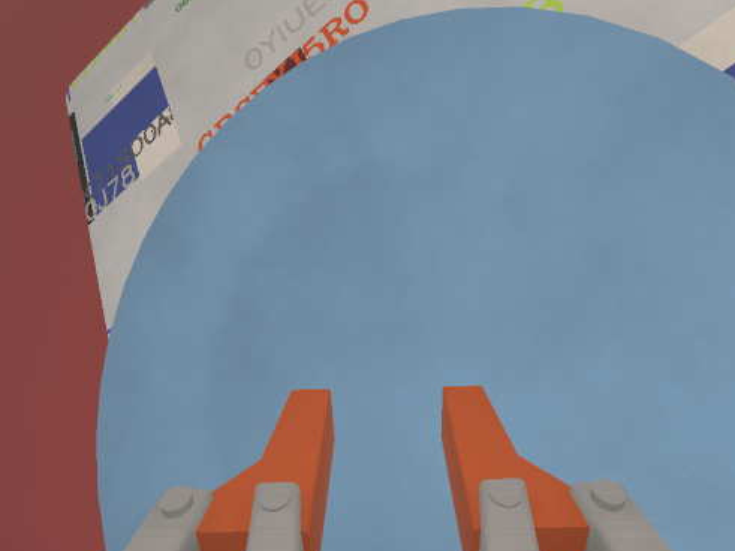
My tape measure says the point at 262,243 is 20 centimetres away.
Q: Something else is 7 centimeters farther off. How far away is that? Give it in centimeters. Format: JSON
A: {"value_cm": 27}
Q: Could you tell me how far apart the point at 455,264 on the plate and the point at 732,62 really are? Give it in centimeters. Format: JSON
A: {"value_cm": 10.3}
